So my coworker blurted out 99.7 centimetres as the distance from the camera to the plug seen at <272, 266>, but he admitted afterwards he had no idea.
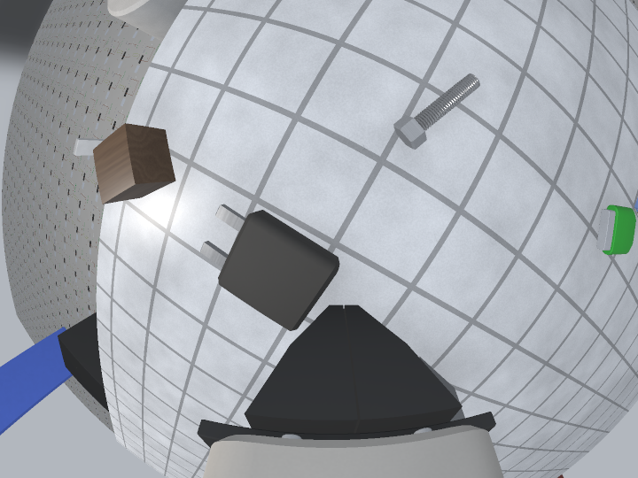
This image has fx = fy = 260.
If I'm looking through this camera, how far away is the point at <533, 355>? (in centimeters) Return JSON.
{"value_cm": 12}

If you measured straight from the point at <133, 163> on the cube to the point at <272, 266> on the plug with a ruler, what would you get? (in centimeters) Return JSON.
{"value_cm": 8.4}

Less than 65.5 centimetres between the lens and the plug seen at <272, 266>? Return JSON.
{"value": true}

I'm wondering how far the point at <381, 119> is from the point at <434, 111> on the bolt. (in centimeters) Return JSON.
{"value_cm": 2.5}

